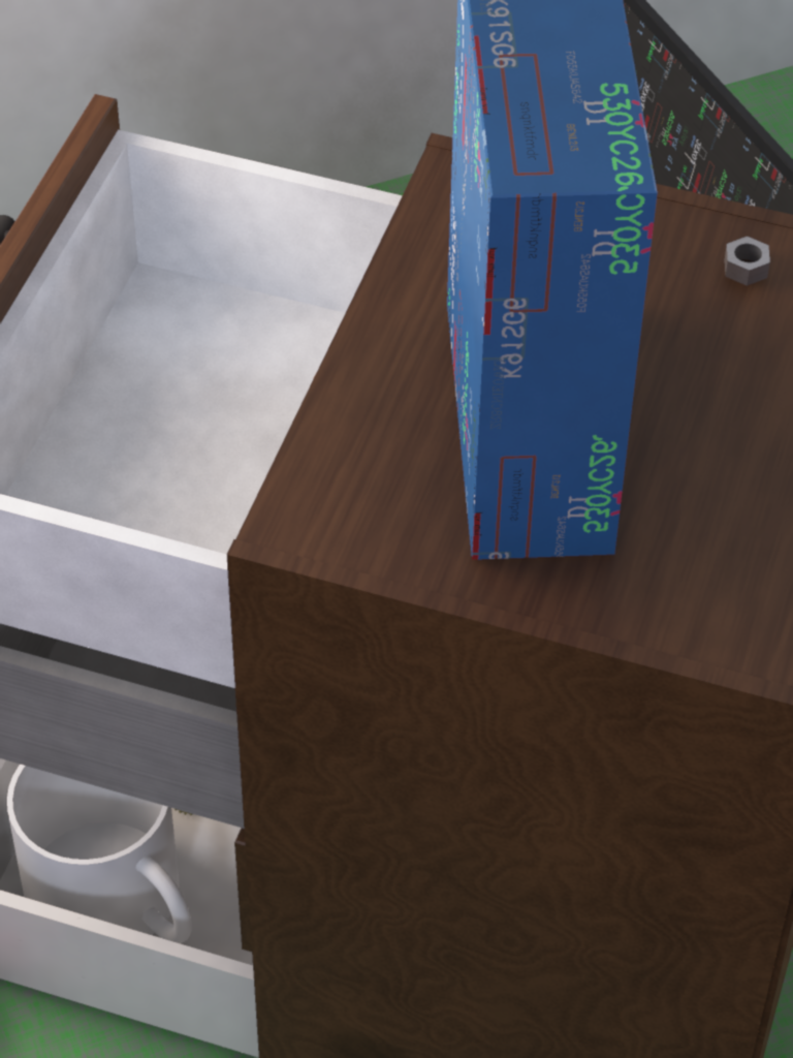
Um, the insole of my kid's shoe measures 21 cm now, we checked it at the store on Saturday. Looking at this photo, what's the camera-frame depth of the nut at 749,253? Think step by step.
Physical size ≈ 2.0 cm
Edges: (725, 260), (769, 260)
Apparent size = 769 - 725 = 44 px
Focal length ≈ 2560 px
Depth = focal length × physical size / apparent size = 2560 × 2.0 / 44 = 116.4 cm
